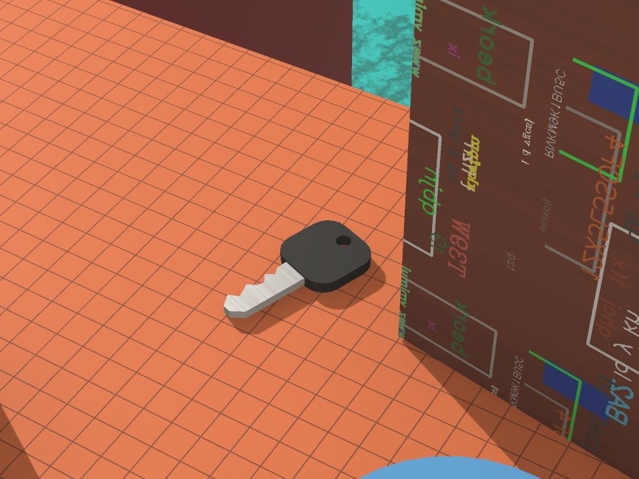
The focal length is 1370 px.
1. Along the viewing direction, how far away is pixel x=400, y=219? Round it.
36 centimeters
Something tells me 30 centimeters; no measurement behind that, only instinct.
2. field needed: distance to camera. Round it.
36 centimeters
